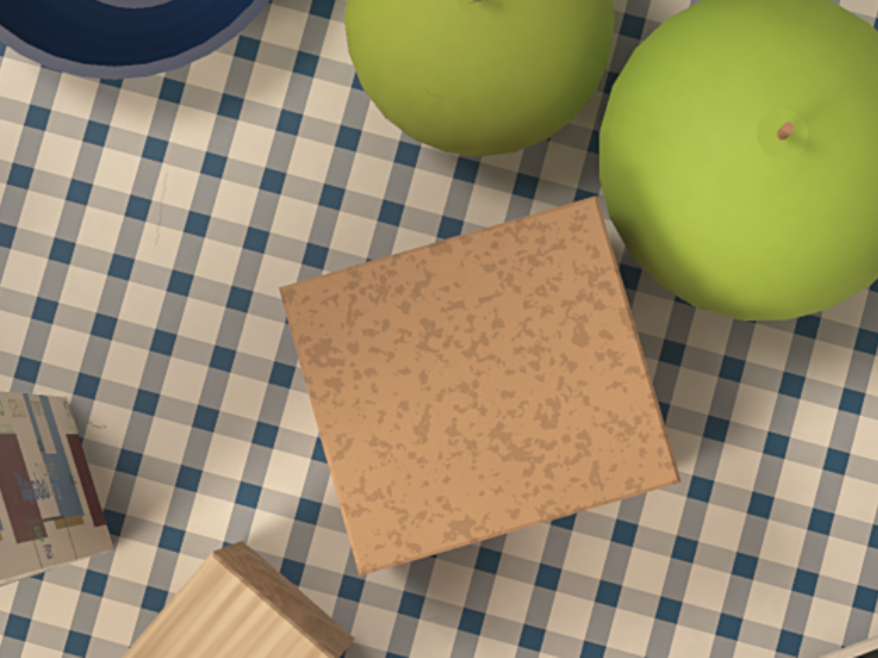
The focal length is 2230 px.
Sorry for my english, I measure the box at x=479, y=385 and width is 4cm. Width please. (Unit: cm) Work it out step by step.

True size ≈ 4.0 cm, as given
No estimate is needed, so the answer is 4.0 cm.
